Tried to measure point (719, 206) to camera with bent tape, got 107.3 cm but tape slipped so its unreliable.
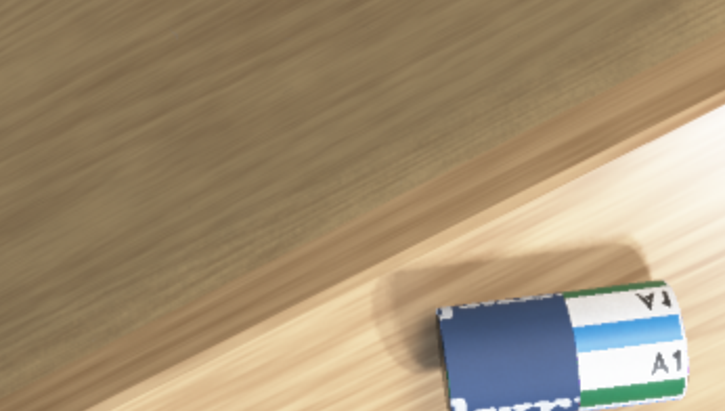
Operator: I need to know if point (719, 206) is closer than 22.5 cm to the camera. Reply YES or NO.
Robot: NO
